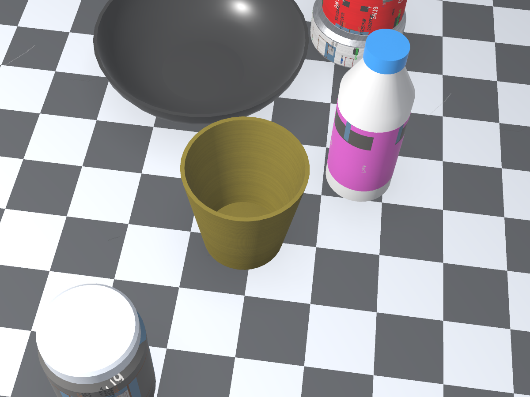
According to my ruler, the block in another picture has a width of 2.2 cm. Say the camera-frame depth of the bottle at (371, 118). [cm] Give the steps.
True size ≈ 5.3 cm
Opposite edges: (336, 105), (406, 124)
Size in the image = √((406 − 336)² + (124 − 105)²) = 73 px
Focal length ≈ 800 px
Depth = focal length × true size ÷ size in the image = 800 × 5.3 ÷ 73 = 58.1 cm
